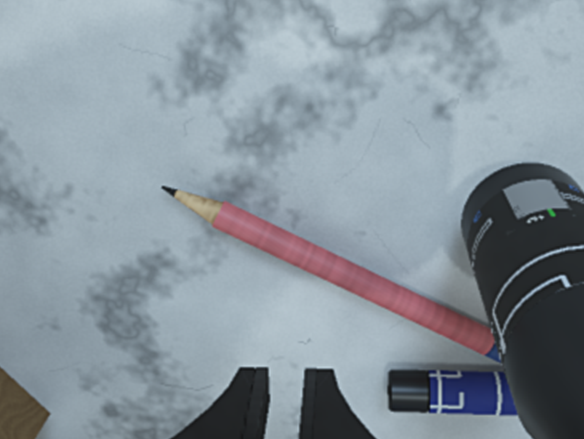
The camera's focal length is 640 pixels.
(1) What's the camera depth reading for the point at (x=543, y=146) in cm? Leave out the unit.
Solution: 20
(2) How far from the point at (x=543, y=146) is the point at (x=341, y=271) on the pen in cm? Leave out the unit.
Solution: 8
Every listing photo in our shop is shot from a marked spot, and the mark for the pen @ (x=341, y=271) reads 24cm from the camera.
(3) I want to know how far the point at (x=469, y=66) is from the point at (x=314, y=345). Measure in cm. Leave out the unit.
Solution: 13
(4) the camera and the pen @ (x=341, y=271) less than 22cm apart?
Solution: no
